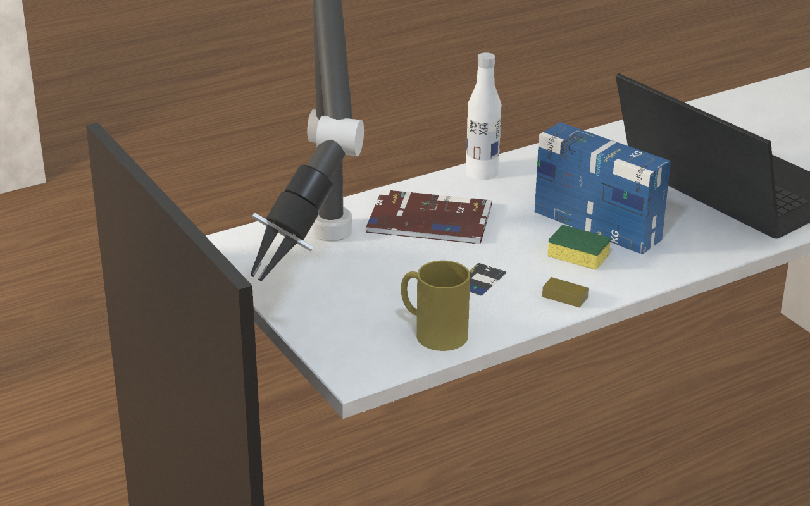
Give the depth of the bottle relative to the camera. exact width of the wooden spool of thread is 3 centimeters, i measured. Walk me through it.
Real size ≈ 5.9 cm
Opposite edges: (468, 115), (501, 116)
Size in the image = √((501 − 468)² + (116 − 115)²) = 33 px
Focal length ≈ 1520 px
Distance from the camera = focal length × real size / size in the image = 1520 × 5.9 / 33 = 271.8 cm
